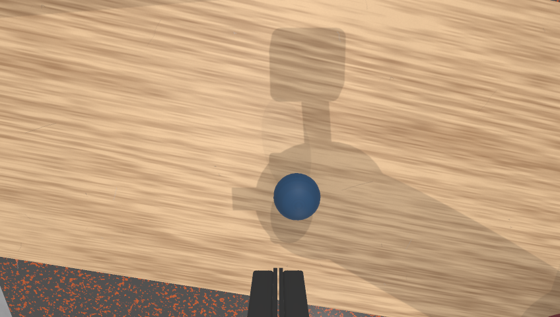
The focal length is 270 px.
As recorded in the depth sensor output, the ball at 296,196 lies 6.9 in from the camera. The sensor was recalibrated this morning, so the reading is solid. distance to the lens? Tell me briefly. 6.9 in, going by the figure you gave.
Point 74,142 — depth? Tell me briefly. The camera is 7.8 in from point 74,142.
